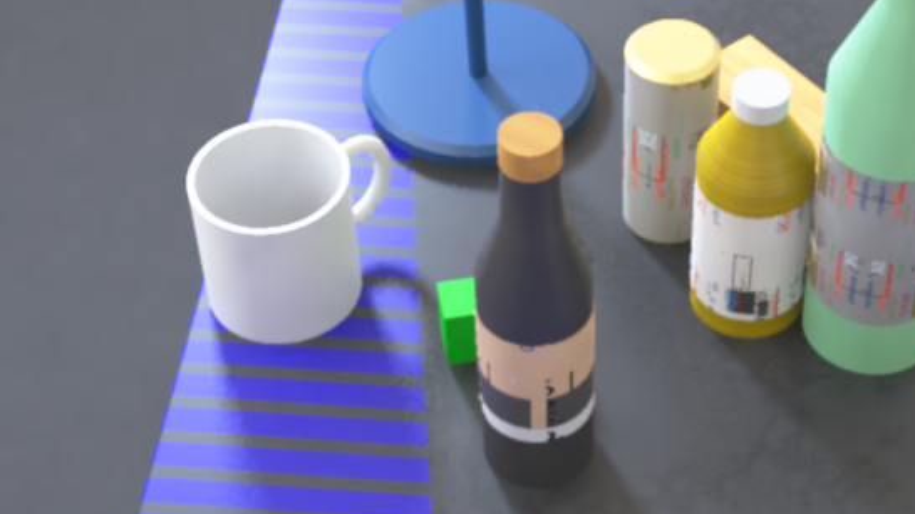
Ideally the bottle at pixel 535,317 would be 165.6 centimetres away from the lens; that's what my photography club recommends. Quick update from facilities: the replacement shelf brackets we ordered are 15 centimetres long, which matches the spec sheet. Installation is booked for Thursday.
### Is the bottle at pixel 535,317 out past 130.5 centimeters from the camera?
no

